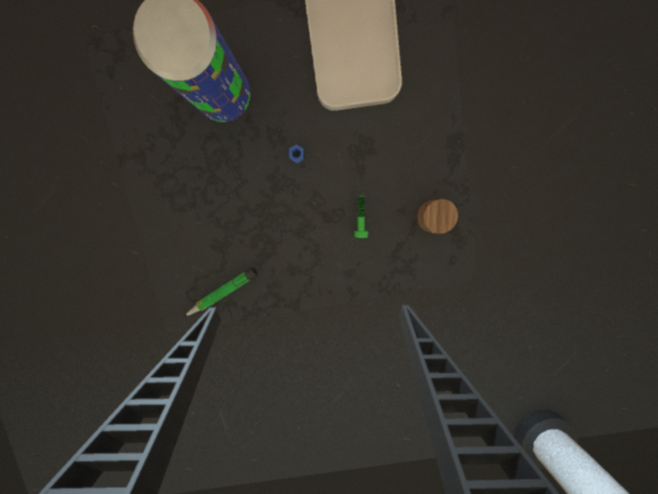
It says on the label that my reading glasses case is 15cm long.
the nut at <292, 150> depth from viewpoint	32.9cm.
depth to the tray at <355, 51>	31.8cm.
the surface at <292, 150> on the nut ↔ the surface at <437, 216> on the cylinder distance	21.3cm.
